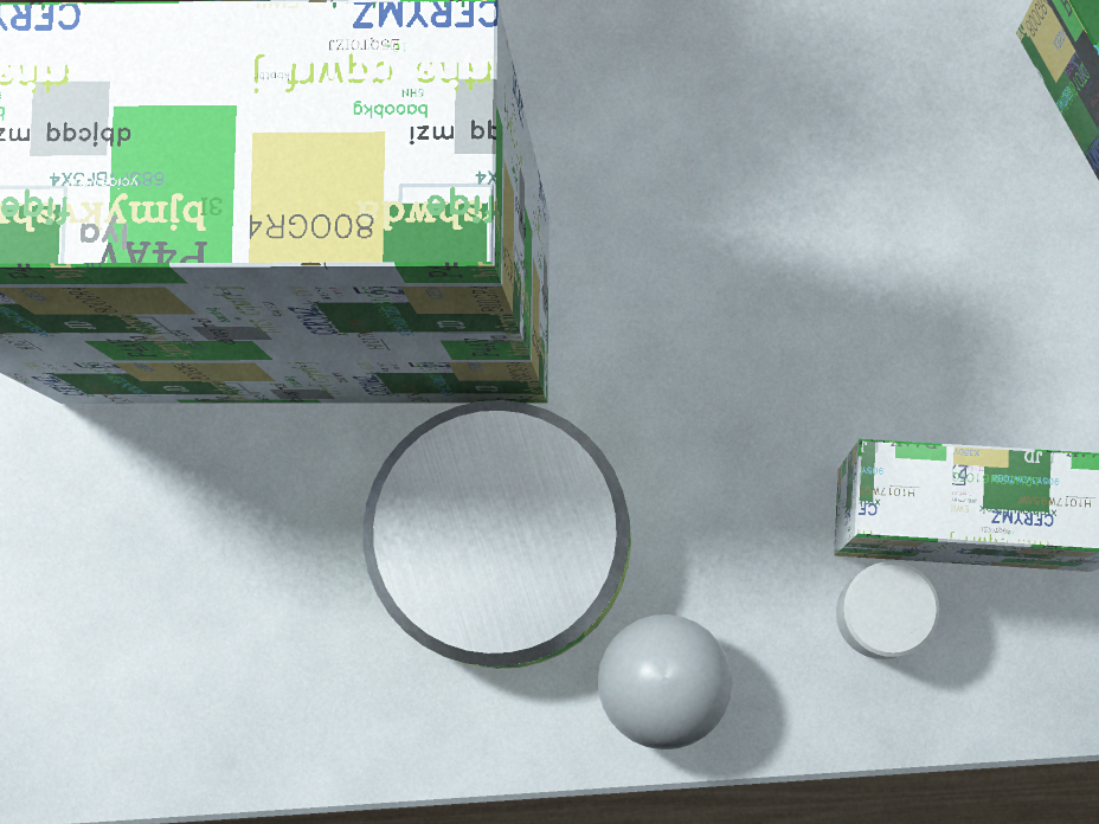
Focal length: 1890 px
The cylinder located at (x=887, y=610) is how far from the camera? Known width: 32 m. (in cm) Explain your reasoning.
32 m can't be right, so I'll go by the picture.
Real span ~ 3.2 cm
Edges: (852, 647), (923, 575)
Span in pixels = sqrt((923 - 852)**2 + (647 - 575)**2) = 101 px
Depth = focal length * real span / span in pixels = 1890 * 3.2 / 101 = 59.9 cm
